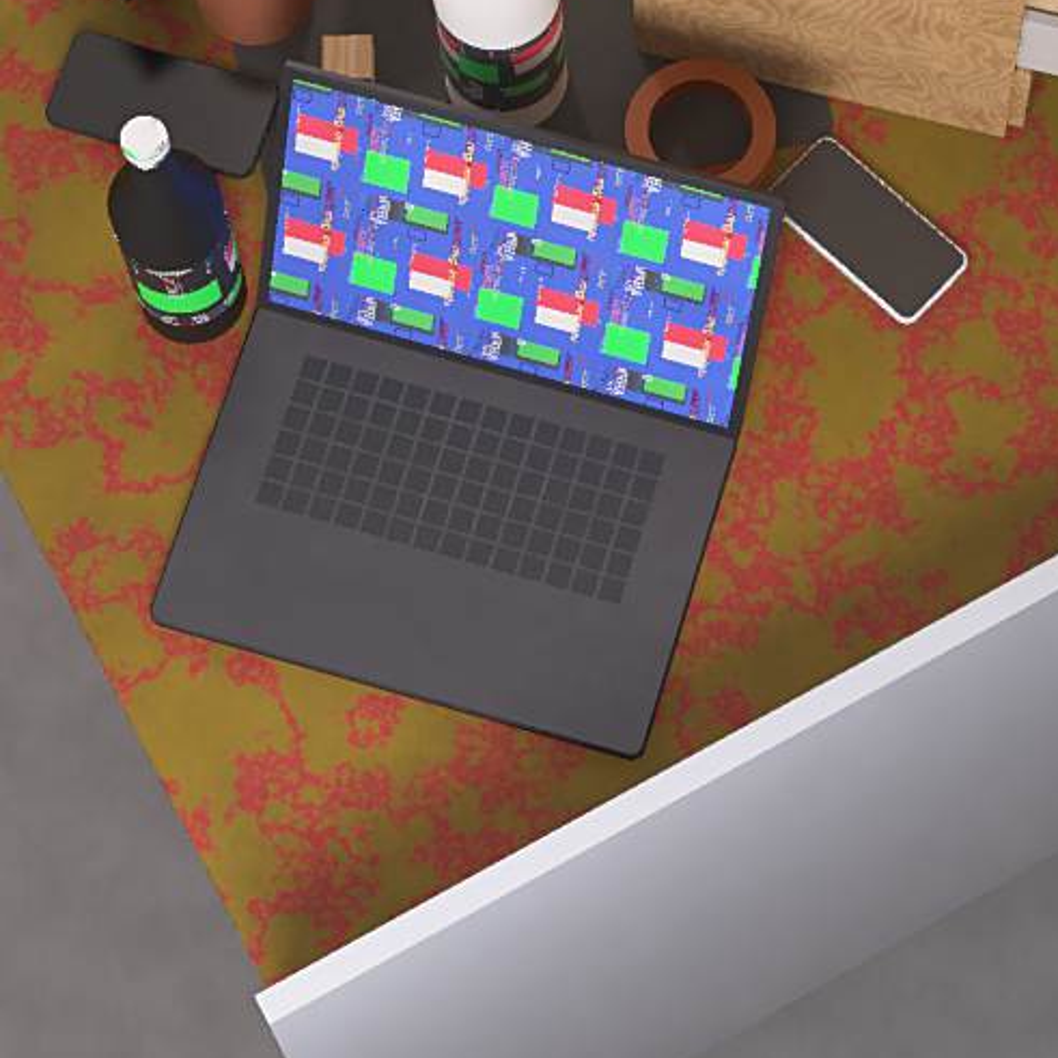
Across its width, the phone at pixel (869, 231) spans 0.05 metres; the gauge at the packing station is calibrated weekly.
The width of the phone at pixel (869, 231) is 0.05 metres.
